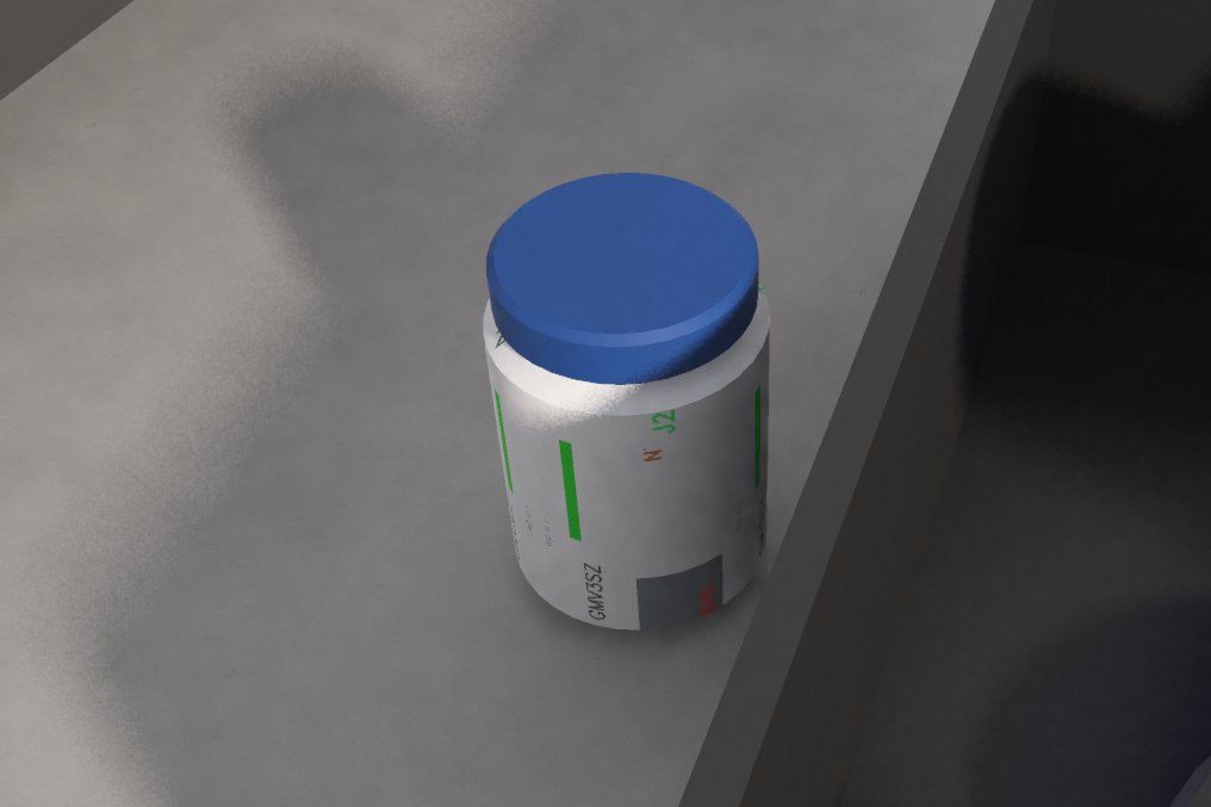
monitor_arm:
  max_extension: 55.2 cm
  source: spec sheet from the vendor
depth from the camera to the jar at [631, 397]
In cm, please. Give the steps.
Actual size ≈ 6.5 cm
Edge pixels: (494, 401), (768, 401)
Apparent size = 768 − 494 = 274 px
Focal length ≈ 1710 px
Distance from the camera = focal length × actual size / apparent size = 1710 × 6.5 / 274 = 40.6 cm
